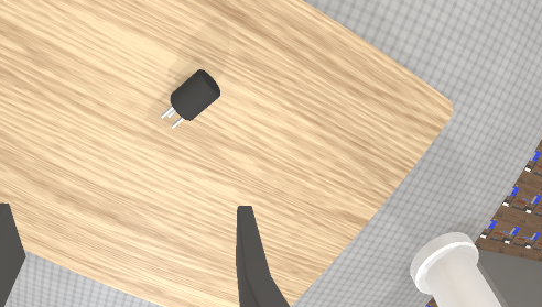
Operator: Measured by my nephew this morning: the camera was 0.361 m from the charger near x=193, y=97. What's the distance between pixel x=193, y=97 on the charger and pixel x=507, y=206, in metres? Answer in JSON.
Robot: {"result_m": 1.596}
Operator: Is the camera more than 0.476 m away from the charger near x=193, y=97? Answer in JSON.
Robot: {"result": false}
